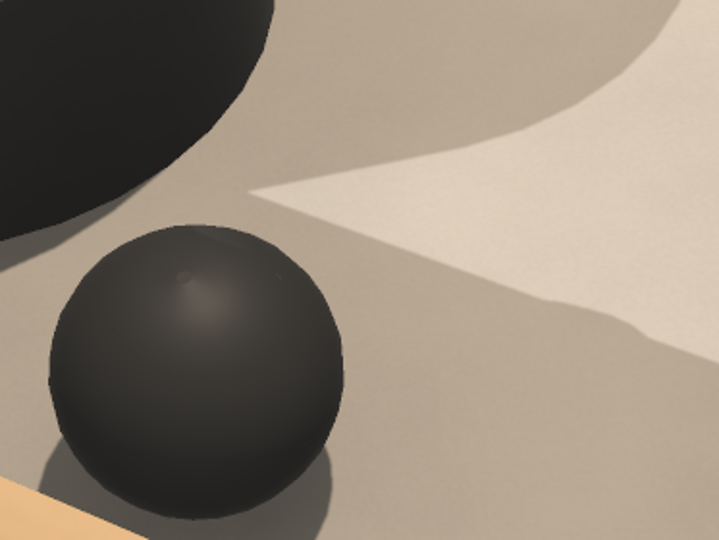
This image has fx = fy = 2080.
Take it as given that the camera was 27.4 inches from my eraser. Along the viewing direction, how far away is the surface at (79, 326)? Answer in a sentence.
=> The depth is 10.6 inches.
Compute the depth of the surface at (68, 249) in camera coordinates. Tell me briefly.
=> Estimated at 12.7 inches.
